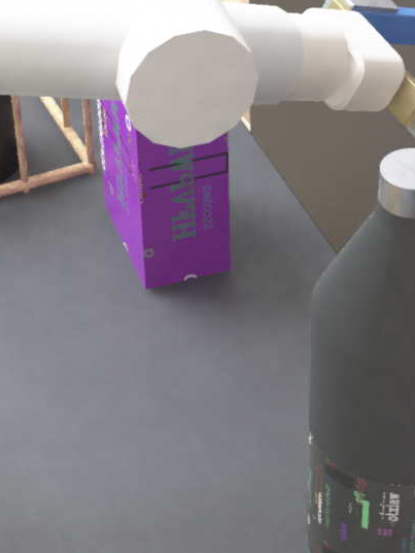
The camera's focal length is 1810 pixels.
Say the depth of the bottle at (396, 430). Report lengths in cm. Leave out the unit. 84.1
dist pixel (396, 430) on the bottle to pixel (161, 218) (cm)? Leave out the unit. 37.8
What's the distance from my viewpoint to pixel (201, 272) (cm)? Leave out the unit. 122.4
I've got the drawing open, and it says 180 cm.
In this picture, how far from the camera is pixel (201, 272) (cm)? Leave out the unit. 180
